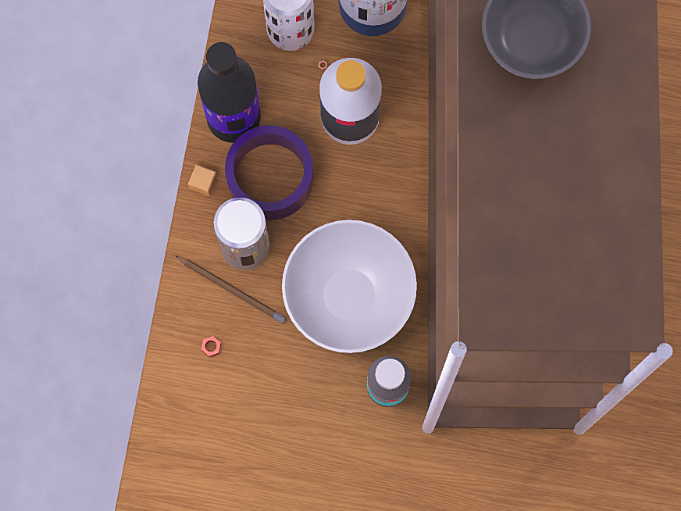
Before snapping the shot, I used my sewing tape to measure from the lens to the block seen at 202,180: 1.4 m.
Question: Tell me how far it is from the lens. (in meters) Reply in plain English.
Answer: The camera sees the block seen at 202,180 at a depth of 1.4 m.

